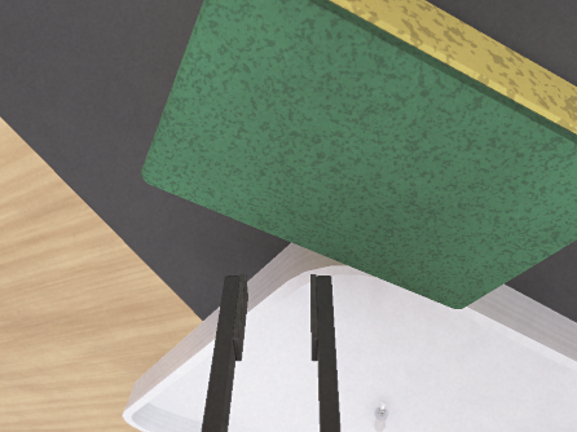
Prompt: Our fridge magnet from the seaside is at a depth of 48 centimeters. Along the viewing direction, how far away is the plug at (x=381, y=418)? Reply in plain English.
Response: The z-distance from the camera to the plug at (x=381, y=418) is 30 centimeters.

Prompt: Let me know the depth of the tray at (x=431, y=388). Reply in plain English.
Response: The camera is separated from the tray at (x=431, y=388) by 28 centimeters.

